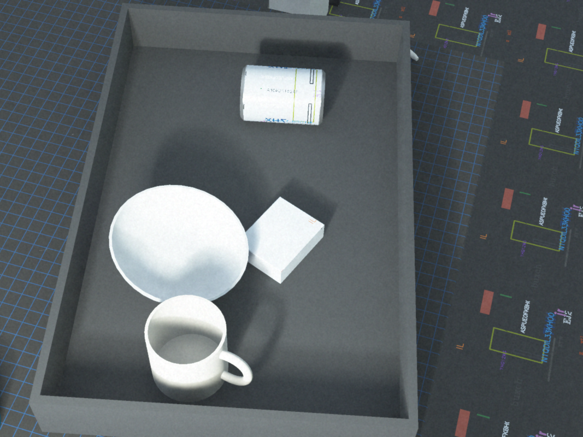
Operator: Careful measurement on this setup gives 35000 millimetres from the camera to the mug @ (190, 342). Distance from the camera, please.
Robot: 35000 millimetres can't be right. It looks like about 1095 millimetres.
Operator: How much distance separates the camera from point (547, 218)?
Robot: 2360 millimetres
